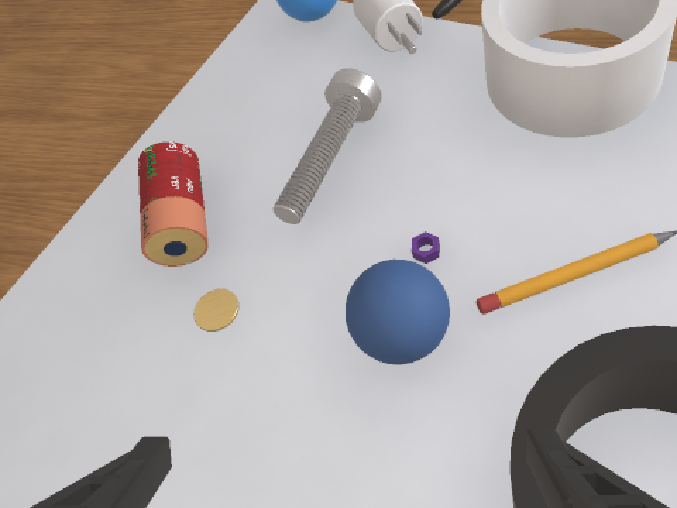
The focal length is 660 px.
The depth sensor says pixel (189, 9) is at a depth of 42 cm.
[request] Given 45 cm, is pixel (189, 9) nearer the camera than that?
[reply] yes
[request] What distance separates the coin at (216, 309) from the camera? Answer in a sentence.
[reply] The range from the camera to the coin at (216, 309) is 28 cm.
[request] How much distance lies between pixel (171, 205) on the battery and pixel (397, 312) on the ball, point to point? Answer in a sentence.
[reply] The vector from pixel (171, 205) on the battery to pixel (397, 312) on the ball has a length of 12 cm.
